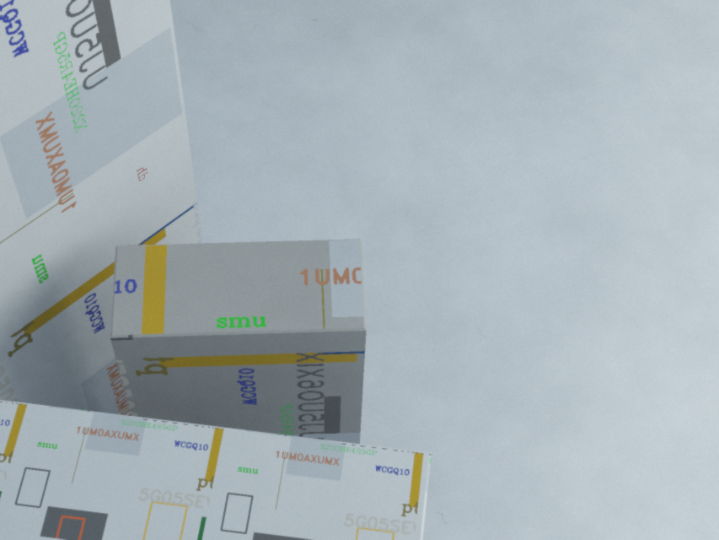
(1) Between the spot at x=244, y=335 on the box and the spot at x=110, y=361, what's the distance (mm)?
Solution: Around 132 mm
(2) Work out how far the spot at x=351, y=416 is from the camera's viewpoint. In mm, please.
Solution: Around 560 mm
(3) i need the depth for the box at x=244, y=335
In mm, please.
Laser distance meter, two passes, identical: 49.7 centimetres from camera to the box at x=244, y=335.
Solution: 497 mm
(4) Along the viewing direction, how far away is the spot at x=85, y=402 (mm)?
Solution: Around 615 mm
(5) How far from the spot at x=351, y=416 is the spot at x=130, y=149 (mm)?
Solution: Around 147 mm
